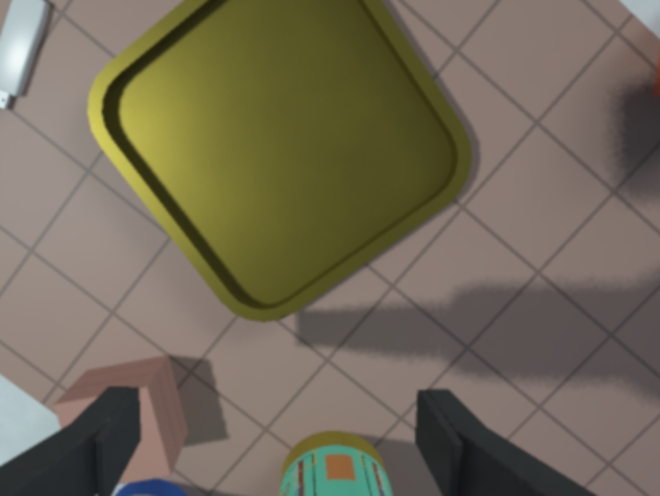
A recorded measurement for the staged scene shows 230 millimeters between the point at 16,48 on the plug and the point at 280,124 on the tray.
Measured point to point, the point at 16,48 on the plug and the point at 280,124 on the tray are 230 millimeters apart.
